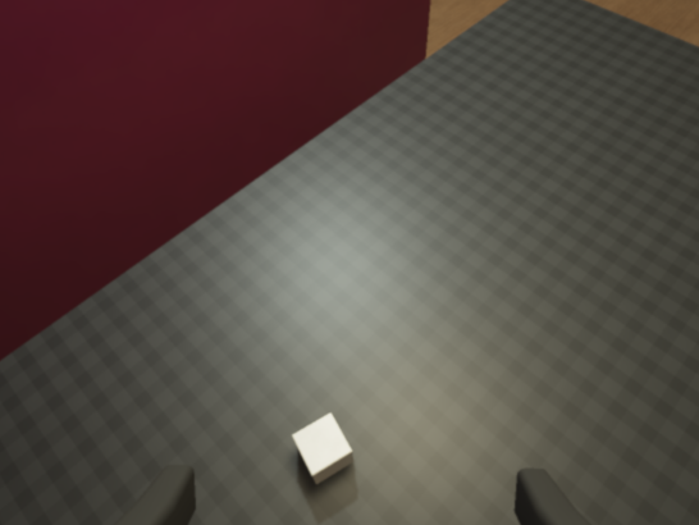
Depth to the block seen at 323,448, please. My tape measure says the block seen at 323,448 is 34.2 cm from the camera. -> 34.2 cm
